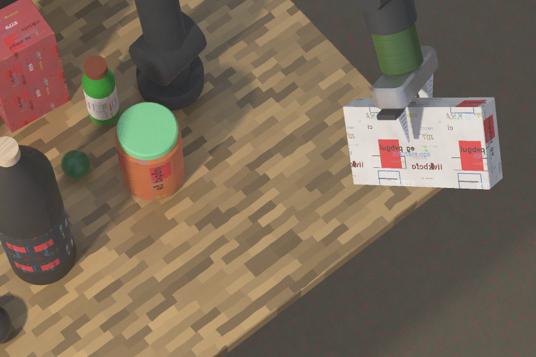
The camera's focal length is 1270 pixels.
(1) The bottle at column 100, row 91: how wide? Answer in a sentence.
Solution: It's about 0.04 metres across.
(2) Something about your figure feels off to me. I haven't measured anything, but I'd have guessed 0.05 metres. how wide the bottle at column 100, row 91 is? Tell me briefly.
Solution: Close to 0.04 metres.
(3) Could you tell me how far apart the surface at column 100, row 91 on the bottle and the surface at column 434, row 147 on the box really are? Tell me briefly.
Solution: Estimated: 0.51 metres.
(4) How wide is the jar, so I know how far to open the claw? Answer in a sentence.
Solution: That'd be about 0.08 metres.
